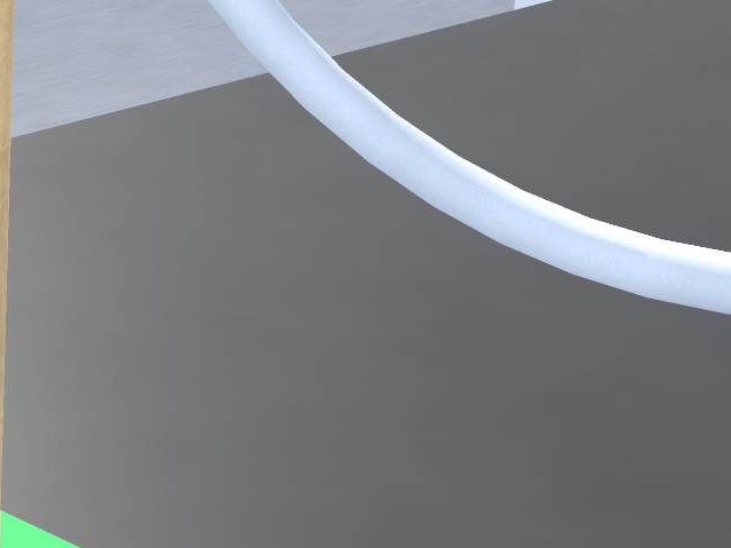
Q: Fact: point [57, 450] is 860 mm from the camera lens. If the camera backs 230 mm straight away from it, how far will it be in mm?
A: 1090 mm.
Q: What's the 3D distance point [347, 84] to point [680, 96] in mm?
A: Approx. 570 mm.
